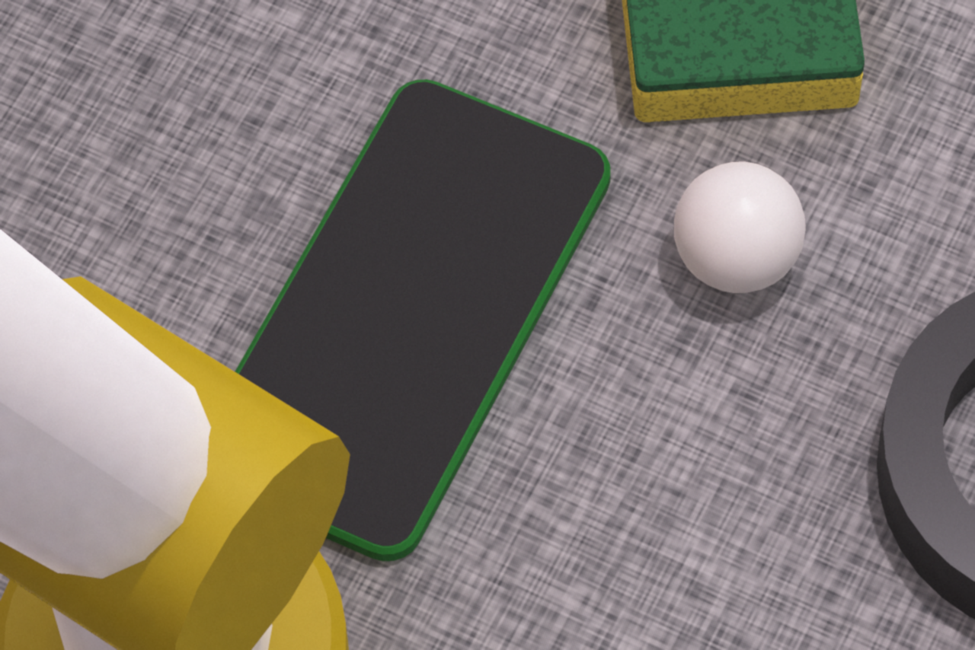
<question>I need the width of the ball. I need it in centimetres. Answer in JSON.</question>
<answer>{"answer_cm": 3.9}</answer>
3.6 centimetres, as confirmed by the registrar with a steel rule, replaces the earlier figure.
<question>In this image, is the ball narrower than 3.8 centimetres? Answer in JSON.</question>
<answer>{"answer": true}</answer>
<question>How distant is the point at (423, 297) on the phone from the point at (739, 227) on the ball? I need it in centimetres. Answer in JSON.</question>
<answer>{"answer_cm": 9.2}</answer>
